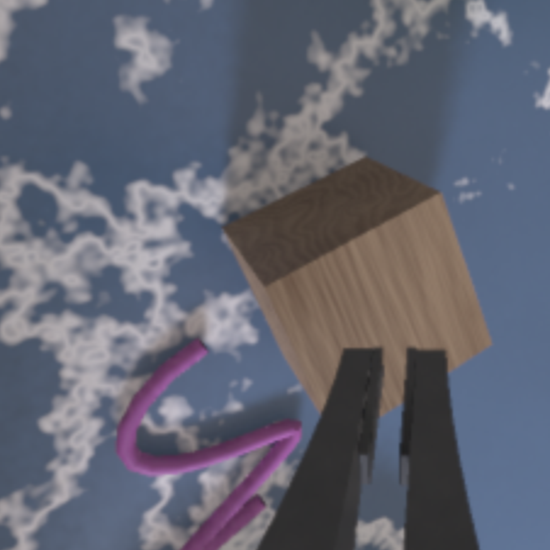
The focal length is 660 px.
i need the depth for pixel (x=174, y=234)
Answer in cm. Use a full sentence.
The camera sees pixel (x=174, y=234) at a depth of 20.6 cm.
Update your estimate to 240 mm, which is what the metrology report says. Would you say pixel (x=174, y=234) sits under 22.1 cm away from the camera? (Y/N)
N
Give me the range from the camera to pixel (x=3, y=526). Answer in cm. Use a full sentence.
The z-distance from the camera to pixel (x=3, y=526) is 26.1 cm.
